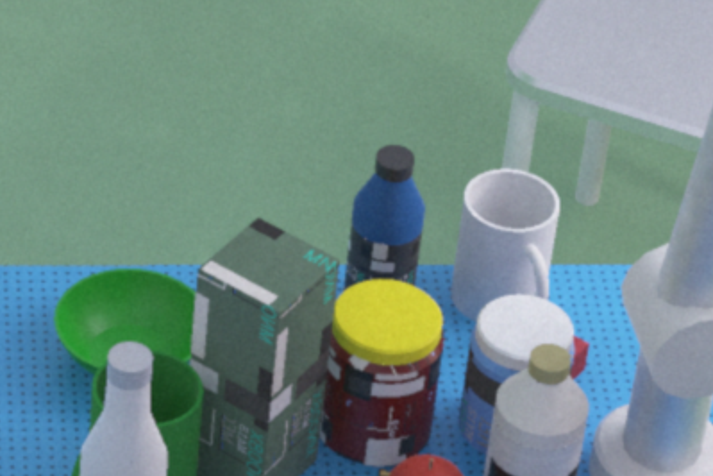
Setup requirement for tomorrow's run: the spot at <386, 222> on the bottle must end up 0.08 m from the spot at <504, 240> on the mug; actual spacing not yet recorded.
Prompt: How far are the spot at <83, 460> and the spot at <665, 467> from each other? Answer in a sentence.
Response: It's about 0.46 m.

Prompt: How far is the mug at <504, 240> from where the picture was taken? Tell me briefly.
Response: 2.61 m.

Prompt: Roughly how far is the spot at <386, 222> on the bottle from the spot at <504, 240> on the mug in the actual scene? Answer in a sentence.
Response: I'd say 0.1 m.

